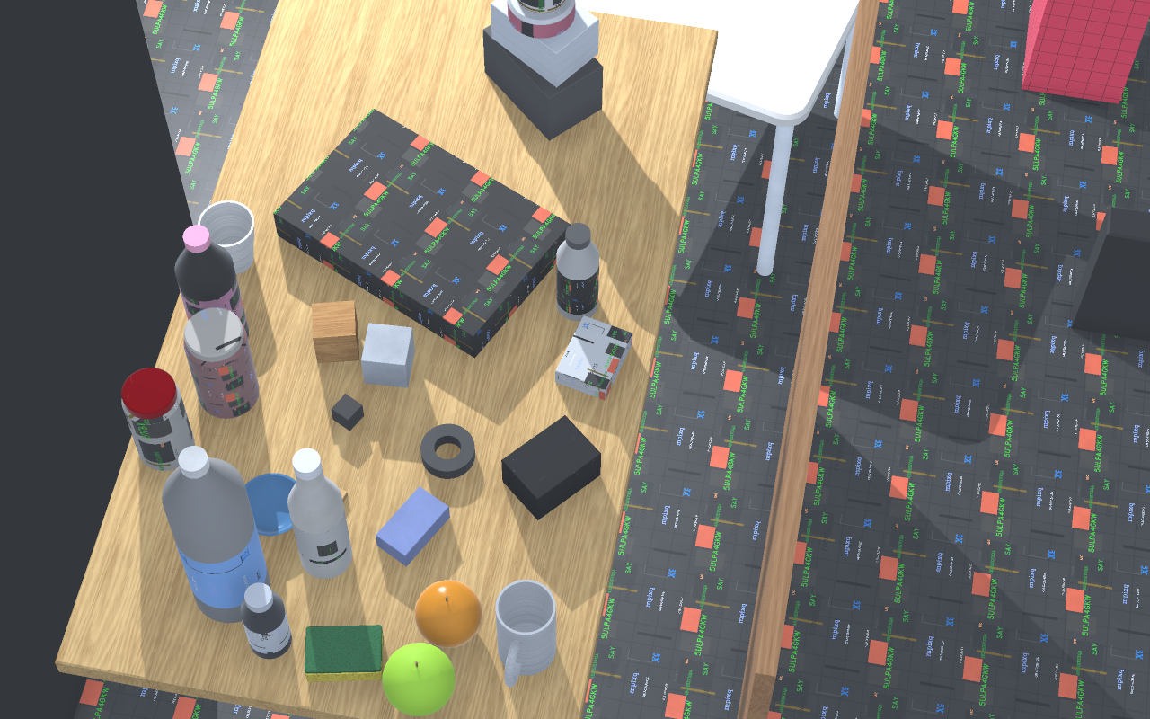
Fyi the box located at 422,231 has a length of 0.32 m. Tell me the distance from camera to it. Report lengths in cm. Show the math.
Real size = 32.0 cm (your figure)
Edge pixels: (320, 165), (528, 294)
Size in pixels = sqrt((528 - 320)^2 + (294 - 165)^2) = 245 px
Focal length ≈ 2180 px
Depth = focal length * real size / size in pixels = 2180 * 32.0 / 245 = 284.7 cm
